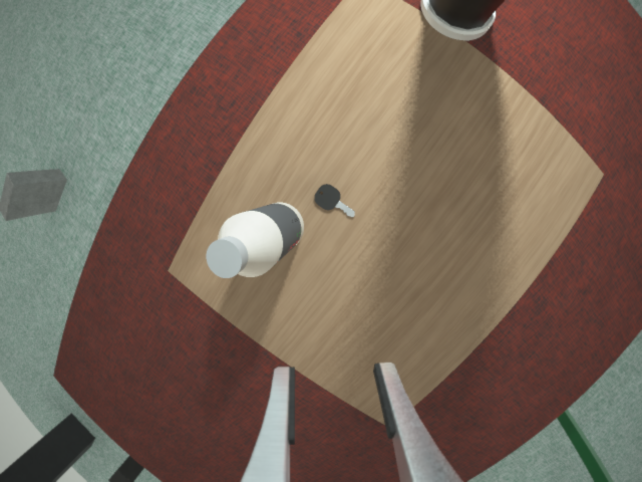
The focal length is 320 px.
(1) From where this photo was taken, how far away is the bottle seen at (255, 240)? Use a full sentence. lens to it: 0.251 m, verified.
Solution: The bottle seen at (255, 240) is at a depth of 0.251 m.
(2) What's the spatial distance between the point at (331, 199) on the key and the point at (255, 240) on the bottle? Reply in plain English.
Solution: Straight-line distance, the point at (331, 199) on the key to the point at (255, 240) on the bottle: 0.133 m.
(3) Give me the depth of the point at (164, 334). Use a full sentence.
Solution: The distance between the lens and the point at (164, 334) is 0.445 m.
